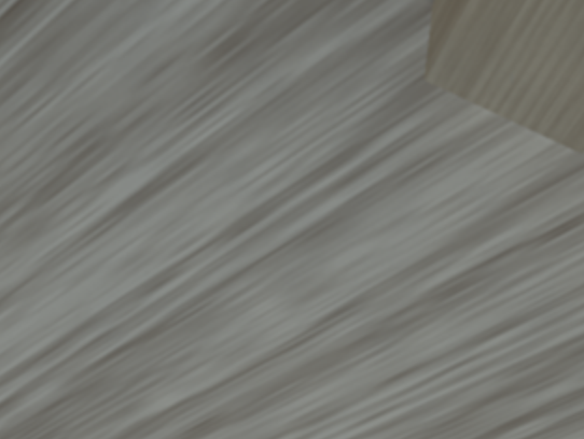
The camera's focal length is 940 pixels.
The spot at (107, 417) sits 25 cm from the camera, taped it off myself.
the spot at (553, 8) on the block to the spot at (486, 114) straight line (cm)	5
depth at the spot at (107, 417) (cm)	25
